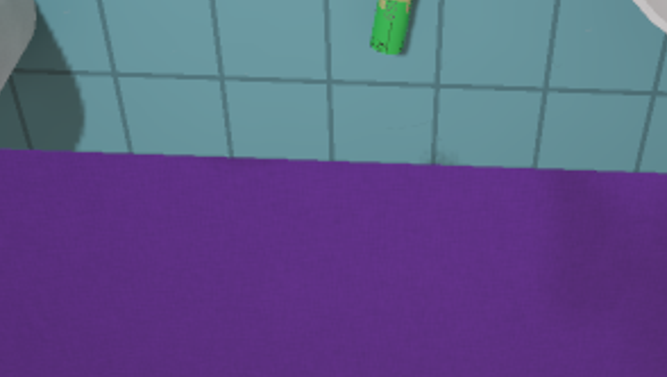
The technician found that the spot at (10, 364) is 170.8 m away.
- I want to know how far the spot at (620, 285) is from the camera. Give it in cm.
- About 139.5 cm
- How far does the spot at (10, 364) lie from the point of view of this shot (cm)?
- Roughly 170.8 cm. The 170.8 m figure must have the wrong number or unit.
